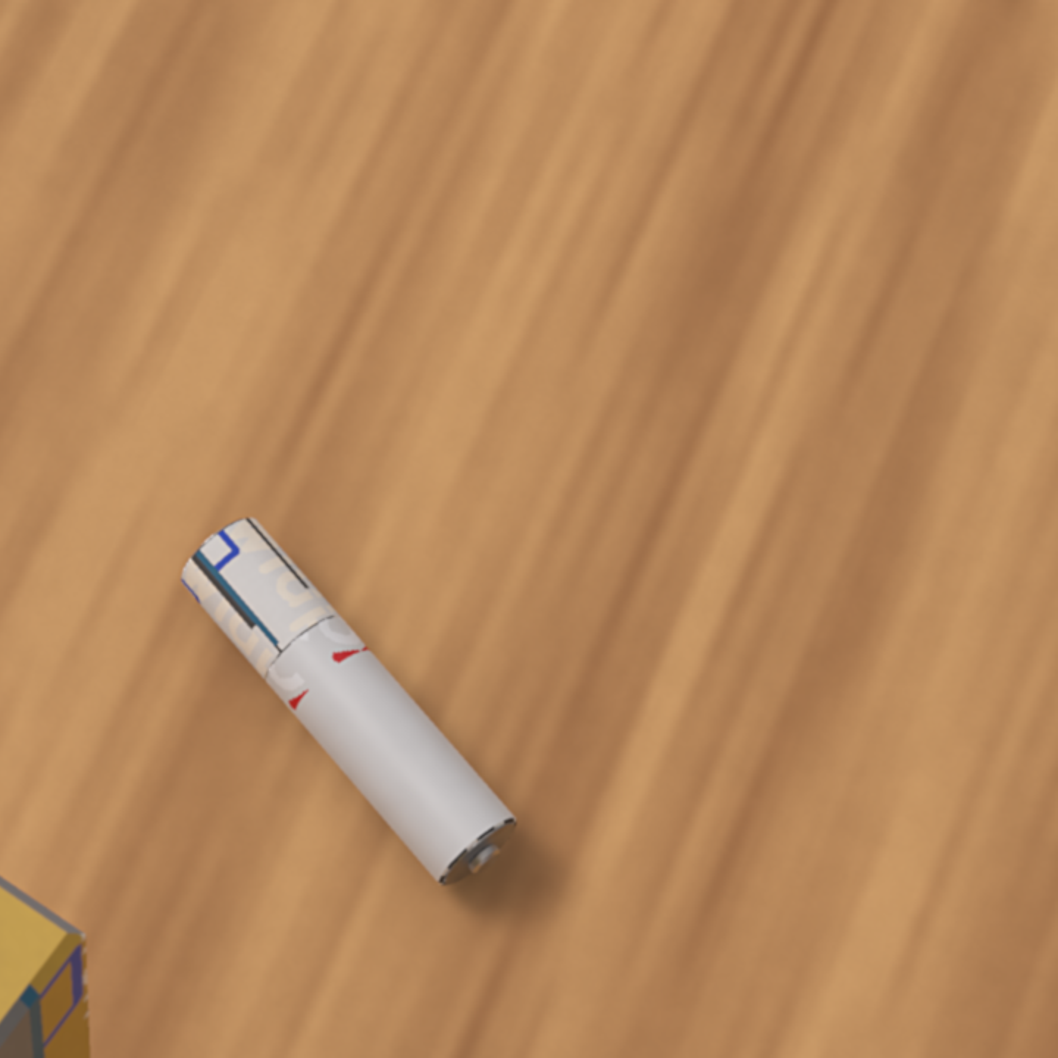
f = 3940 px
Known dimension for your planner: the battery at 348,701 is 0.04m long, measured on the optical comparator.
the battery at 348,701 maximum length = 0.04m
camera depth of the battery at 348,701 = 0.36m
